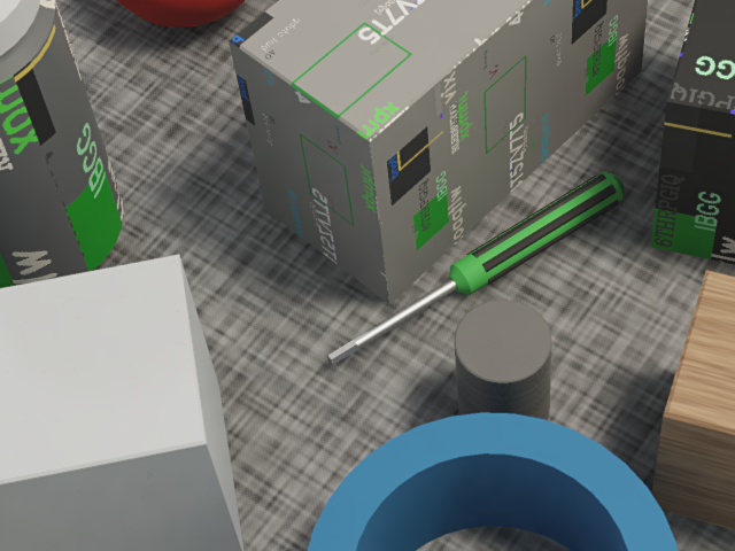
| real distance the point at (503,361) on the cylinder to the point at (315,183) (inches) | 3 |
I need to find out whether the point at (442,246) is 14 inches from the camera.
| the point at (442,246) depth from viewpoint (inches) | 22 |
